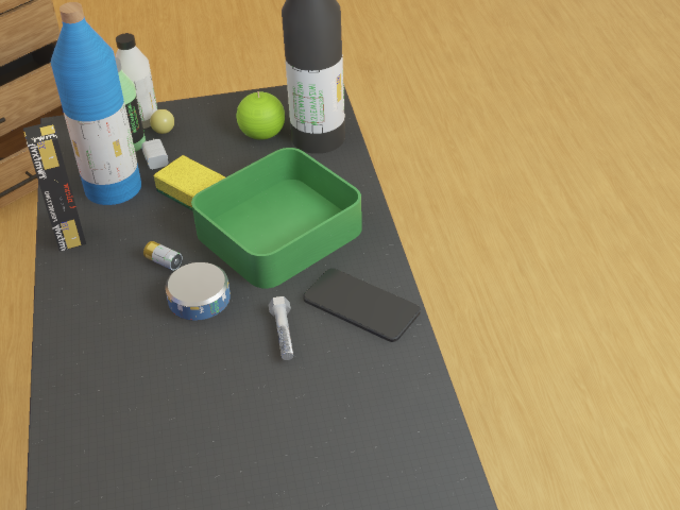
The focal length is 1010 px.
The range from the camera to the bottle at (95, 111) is 1.4 m.
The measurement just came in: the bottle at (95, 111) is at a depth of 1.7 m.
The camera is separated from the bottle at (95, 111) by 1.7 m.
